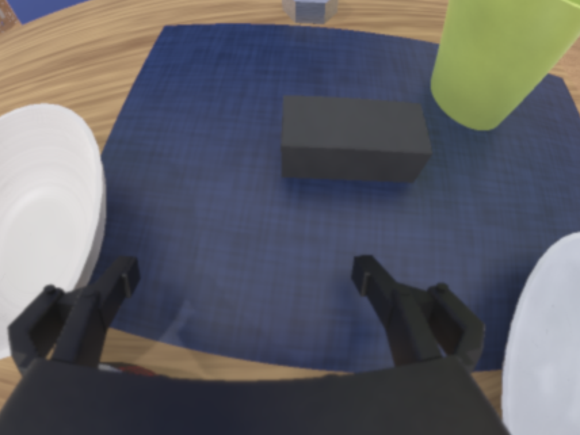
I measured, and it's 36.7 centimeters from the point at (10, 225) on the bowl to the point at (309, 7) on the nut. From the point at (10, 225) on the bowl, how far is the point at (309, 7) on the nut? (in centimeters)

36.7

